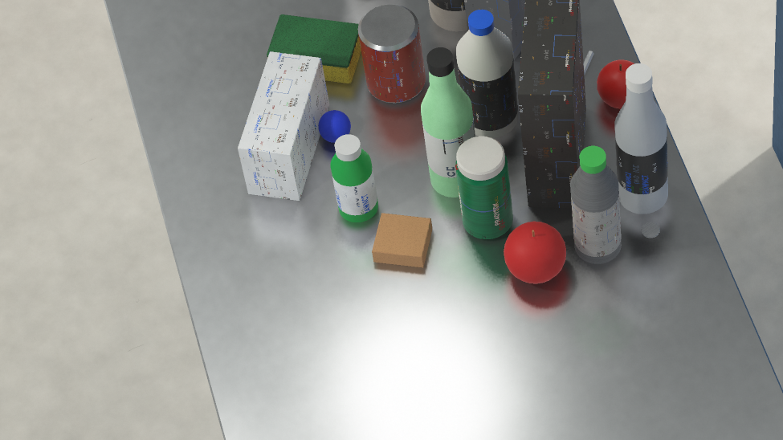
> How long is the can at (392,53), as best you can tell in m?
approximately 0.12 m
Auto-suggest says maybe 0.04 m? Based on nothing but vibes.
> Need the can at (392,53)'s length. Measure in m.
approximately 0.12 m
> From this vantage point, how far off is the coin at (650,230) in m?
approximately 3.15 m
